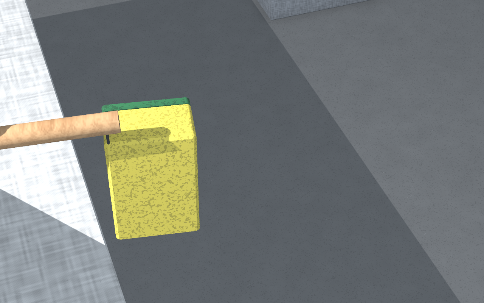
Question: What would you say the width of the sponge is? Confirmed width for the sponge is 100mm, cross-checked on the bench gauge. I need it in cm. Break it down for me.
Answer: Physical size = 10.0 cm (your figure)
No estimate is needed, so the answer is 10.0 cm.
